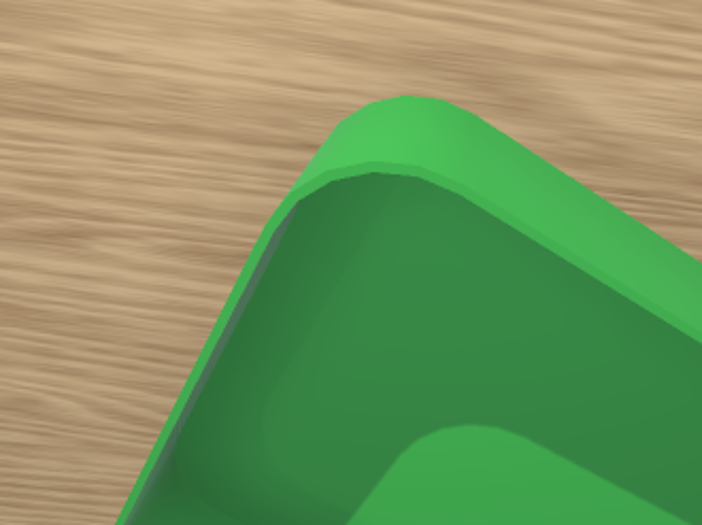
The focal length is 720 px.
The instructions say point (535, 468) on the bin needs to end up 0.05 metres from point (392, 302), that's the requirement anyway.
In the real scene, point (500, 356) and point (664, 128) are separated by 0.1 metres, point to point.
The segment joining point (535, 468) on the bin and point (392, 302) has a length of 0.1 metres.
